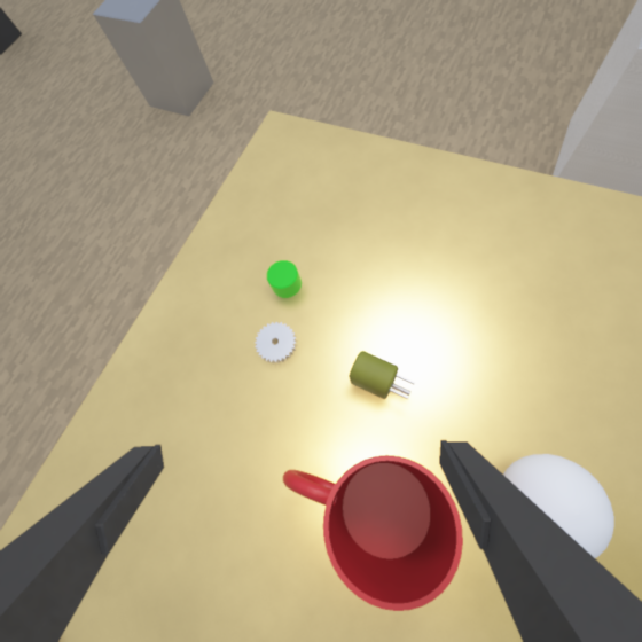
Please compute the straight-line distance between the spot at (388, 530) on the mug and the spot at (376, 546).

1.4 centimeters

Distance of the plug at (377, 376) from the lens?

29.2 centimeters

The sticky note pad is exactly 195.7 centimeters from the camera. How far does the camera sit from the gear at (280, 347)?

34.3 centimeters

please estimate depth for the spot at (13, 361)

141.2 centimeters

